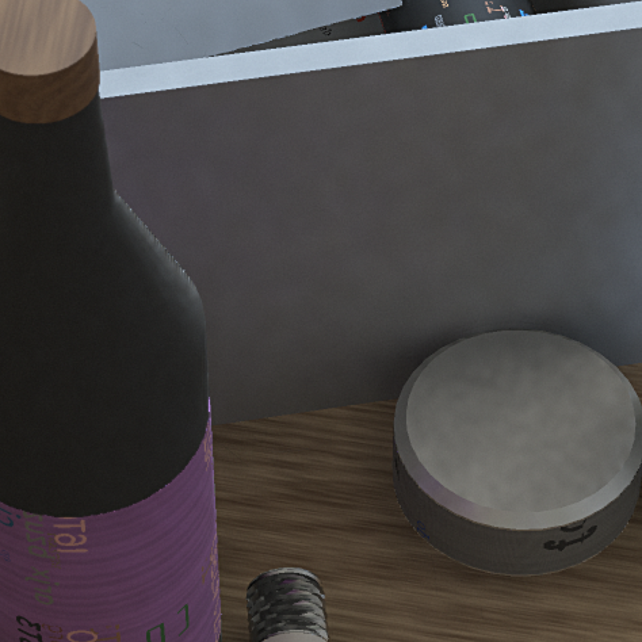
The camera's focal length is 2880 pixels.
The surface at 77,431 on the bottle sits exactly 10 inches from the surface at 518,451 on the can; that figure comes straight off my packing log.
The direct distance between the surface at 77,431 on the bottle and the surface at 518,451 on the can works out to 10 inches.
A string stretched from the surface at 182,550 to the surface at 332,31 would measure 13 inches.
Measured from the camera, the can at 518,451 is 42 inches away.
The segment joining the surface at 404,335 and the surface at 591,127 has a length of 5 inches.
